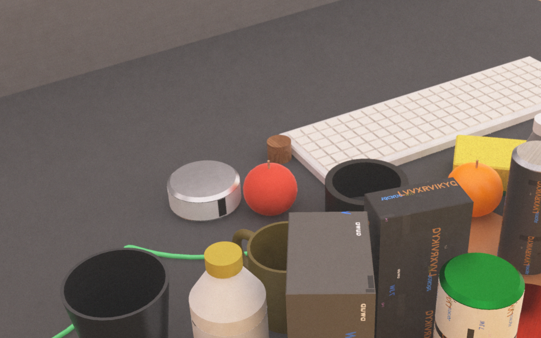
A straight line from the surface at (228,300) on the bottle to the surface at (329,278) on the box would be 0.089 m long.
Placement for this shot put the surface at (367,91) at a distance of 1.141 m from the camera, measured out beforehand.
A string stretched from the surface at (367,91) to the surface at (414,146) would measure 0.186 m.
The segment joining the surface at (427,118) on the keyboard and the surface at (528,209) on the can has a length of 0.31 m.
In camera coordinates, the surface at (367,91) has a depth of 1.141 m.
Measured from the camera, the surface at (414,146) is 0.98 m away.
